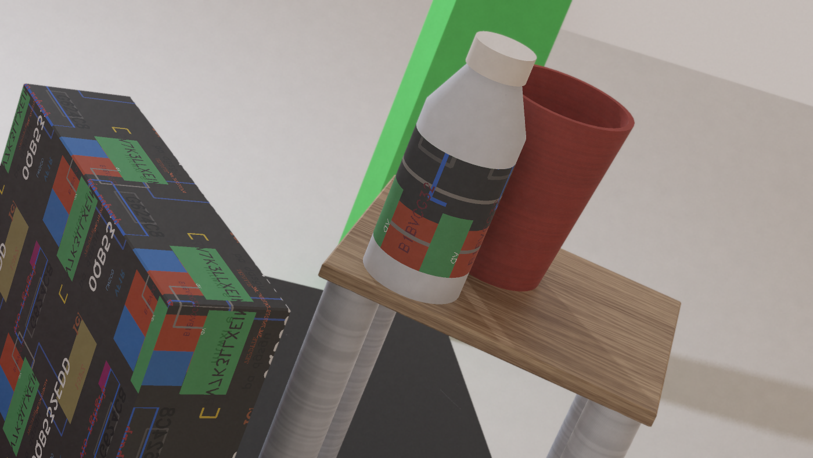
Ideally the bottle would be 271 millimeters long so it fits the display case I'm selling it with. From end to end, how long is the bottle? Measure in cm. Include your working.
Depth ≈ 77.3 cm
Opposite edges: (401, 295), (510, 38)
Size in pixels = √((510 − 401)² + (295 − 38)²) = 279 px
Focal length ≈ 1650 px
Real size = depth × size in pixels ÷ focal length = 77.3 × 279 ÷ 1650 = 13.1 cm
